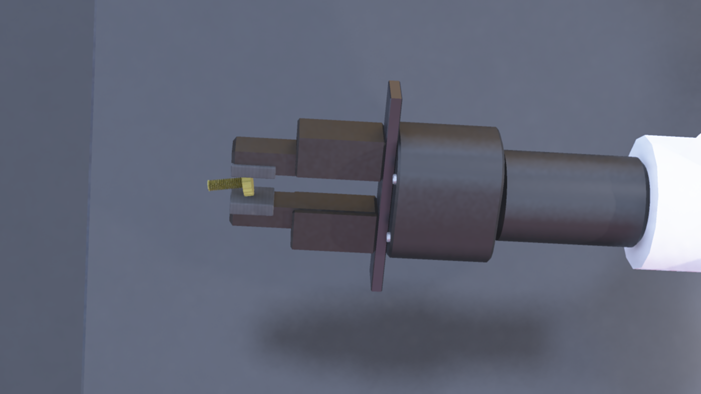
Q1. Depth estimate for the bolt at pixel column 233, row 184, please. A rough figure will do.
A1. 27in

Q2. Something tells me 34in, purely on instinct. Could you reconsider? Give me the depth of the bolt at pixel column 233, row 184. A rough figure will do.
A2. 27in

